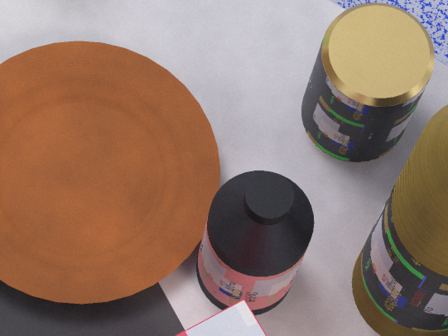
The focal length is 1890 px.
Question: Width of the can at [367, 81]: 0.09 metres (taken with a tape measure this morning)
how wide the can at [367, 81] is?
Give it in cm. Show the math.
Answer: Actual size ≈ 9.0 cm (your figure)
There's nothing to calculate: the width is 9.0 cm.
